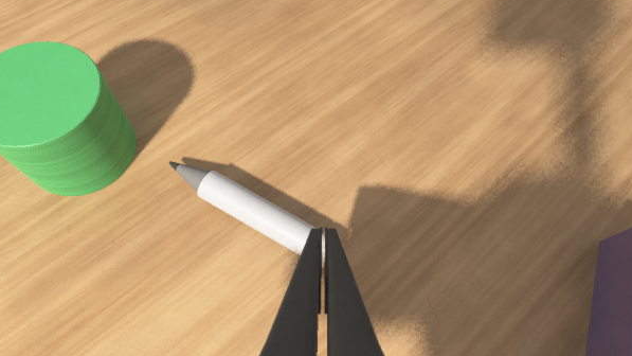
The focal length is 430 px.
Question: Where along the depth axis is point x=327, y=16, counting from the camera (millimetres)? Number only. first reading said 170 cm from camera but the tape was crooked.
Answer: 262

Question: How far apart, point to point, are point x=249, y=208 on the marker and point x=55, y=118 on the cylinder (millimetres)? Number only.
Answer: 83

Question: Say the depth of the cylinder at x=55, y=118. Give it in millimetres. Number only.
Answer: 166

